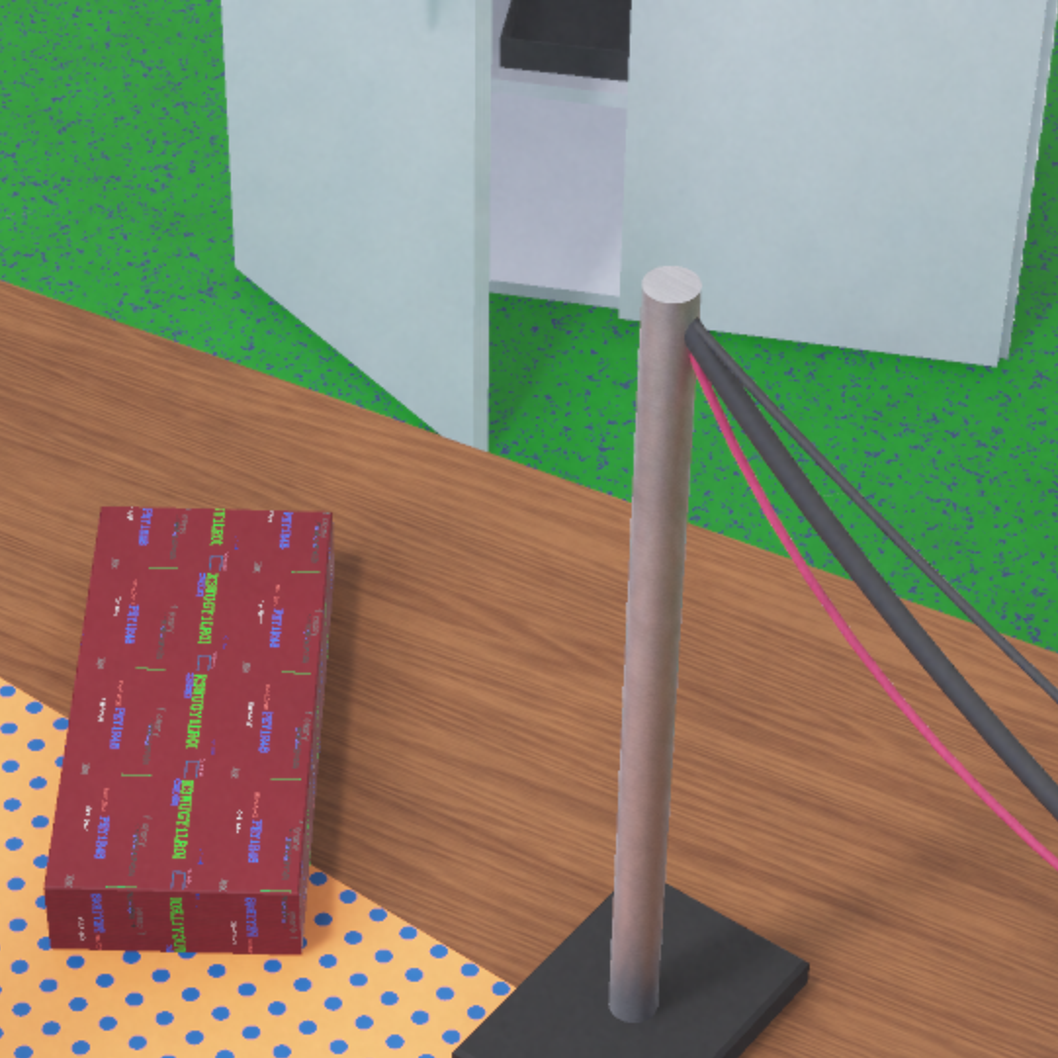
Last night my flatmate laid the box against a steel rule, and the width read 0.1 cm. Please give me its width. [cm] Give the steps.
0.1 cm can't be right, so I'll go by the picture.
Distance ≈ 146.2 cm
Endpoints: (69, 720), (319, 741)
Size in pixels = √((319 − 69)² + (741 − 720)²) = 251 px
Focal length ≈ 3760 px
Real size = distance × size in pixels ÷ focal length = 146.2 × 251 ÷ 3760 = 9.8 cm
